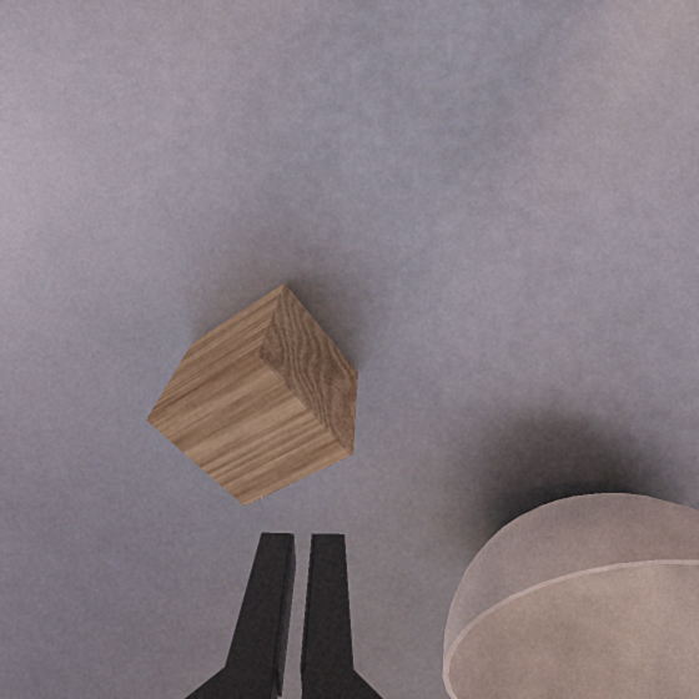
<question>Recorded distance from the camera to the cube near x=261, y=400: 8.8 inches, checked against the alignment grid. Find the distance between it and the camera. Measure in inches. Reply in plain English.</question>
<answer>It's 8.8 inches.</answer>
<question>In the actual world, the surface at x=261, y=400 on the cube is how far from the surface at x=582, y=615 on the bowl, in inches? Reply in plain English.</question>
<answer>13 inches</answer>
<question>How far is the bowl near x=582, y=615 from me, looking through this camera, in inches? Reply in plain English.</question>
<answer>That's 15.4 inches.</answer>
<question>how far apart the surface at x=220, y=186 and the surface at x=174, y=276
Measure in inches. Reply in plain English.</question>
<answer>I get 2.2 inches.</answer>
